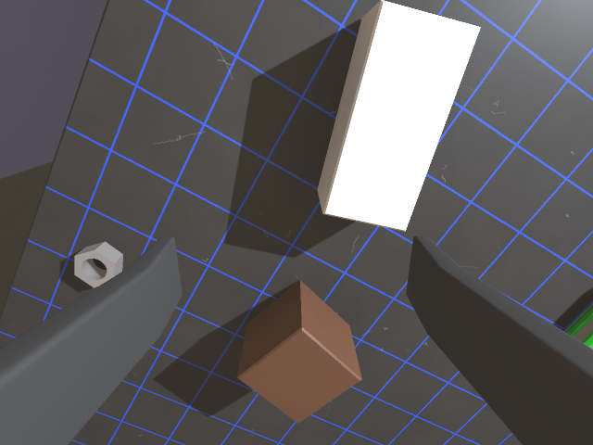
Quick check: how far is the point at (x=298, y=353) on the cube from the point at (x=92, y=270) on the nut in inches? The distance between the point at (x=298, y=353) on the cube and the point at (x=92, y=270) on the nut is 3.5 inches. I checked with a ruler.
3.5
